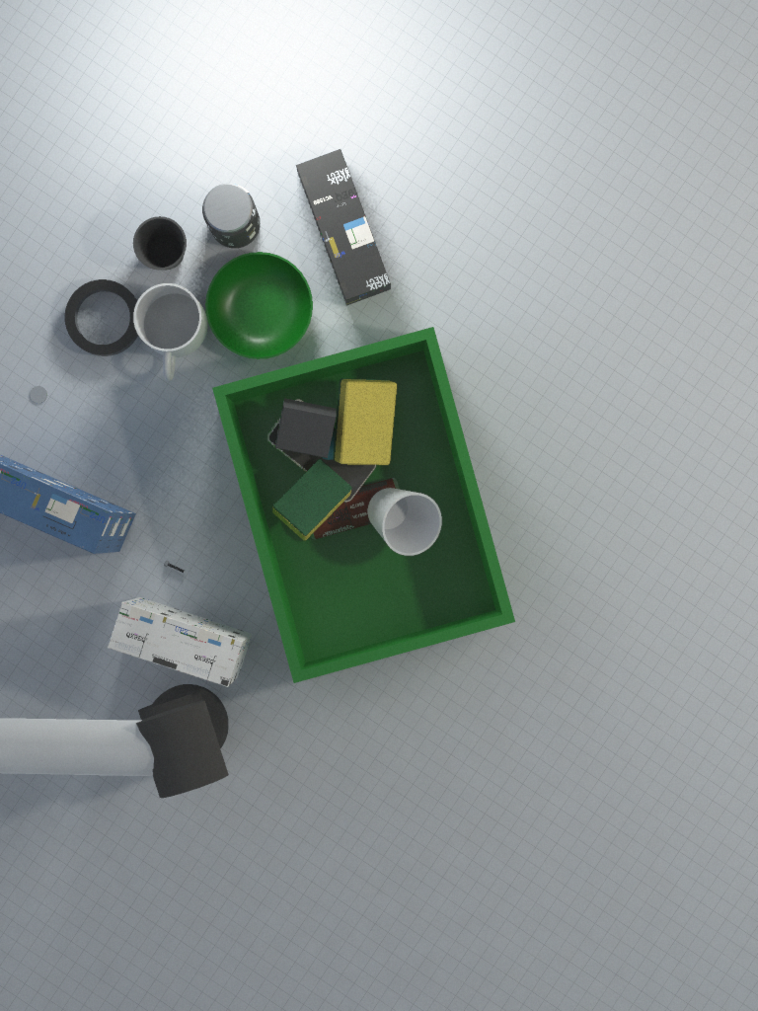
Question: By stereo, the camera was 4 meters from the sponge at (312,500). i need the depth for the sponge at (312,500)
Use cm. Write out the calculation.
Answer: Depth ≈ 400.0 cm (given)
Answer: 400.0 cm
